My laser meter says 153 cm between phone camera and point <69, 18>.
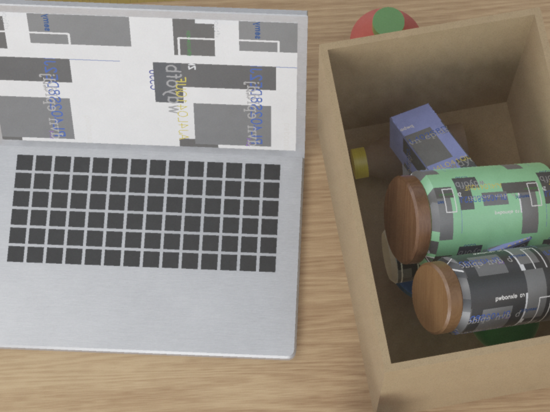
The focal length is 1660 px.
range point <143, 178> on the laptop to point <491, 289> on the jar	41 cm.
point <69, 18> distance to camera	153 cm.
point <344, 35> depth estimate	171 cm.
